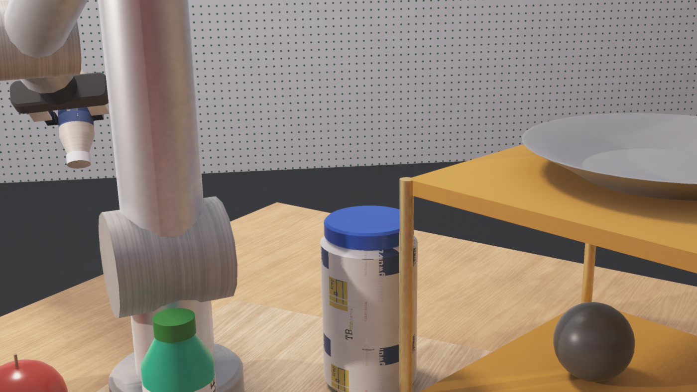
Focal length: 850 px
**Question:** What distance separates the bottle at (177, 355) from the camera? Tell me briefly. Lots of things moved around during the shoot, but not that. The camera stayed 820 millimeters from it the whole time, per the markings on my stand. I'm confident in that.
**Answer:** The bottle at (177, 355) has a depth from the camera of 820 millimeters.

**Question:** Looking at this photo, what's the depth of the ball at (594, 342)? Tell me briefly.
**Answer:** Seen from the camera, the ball at (594, 342) lies at a depth of 944 millimeters.

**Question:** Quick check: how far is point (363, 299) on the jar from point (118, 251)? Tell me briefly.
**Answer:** Point (363, 299) on the jar and point (118, 251) are 269 millimeters apart.

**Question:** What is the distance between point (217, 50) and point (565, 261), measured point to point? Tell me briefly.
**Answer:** The direct distance between point (217, 50) and point (565, 261) works out to 4251 millimeters.

